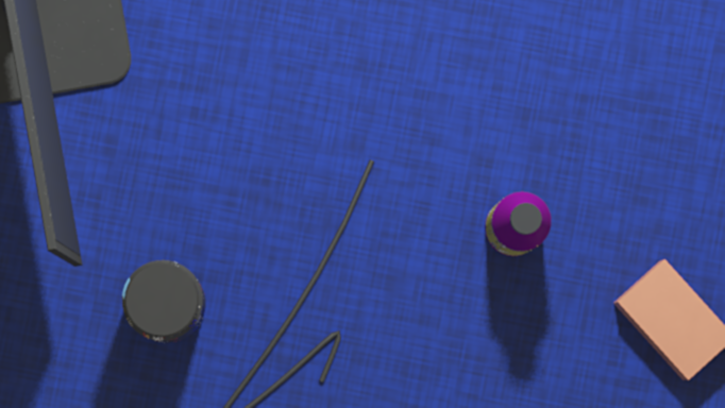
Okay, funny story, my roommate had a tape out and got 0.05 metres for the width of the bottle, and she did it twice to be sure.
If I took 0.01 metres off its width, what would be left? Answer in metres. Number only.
0.04
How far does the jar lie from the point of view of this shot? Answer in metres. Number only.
2.72
